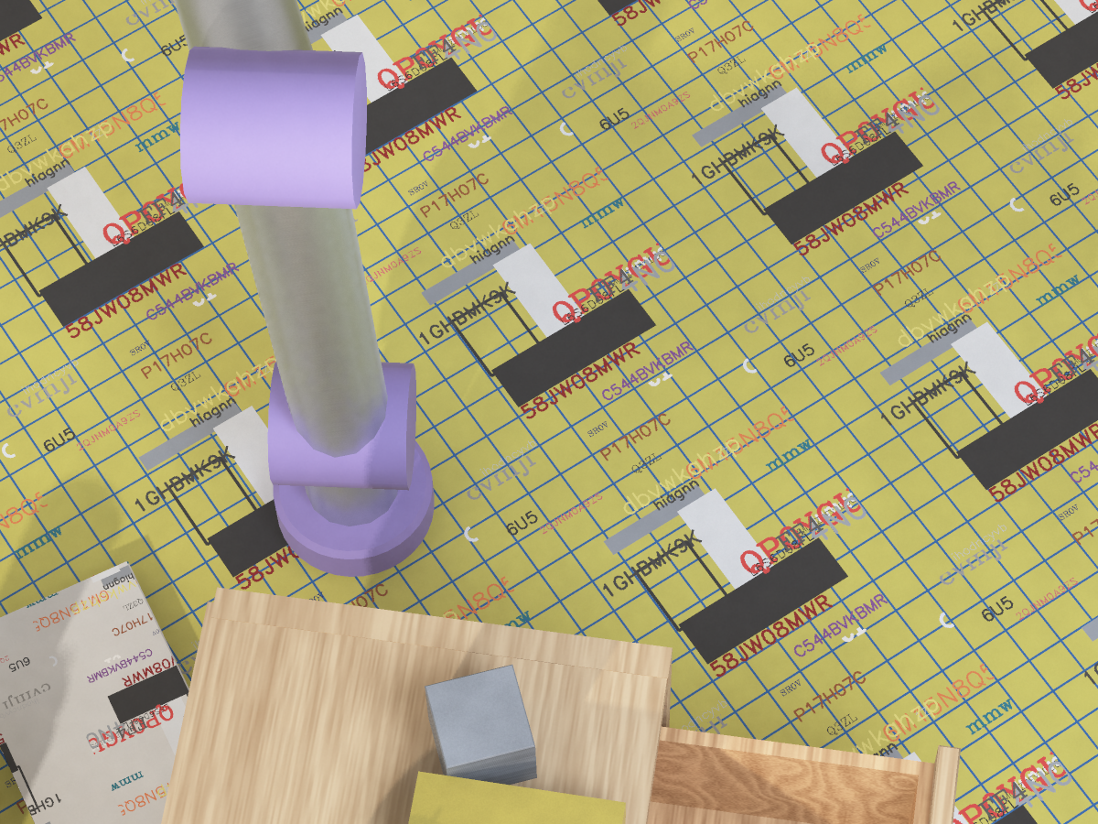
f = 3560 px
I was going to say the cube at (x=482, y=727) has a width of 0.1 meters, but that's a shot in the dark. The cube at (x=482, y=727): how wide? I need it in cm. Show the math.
Distance ≈ 184.9 cm
Endpoints: (435, 743), (527, 720)
Size in pixels = √((527 - 435)² + (743 - 720)²) = 95 px
True size = distance · size in pixels / focal length = 184.9 · 95 / 3560 = 4.9 cm
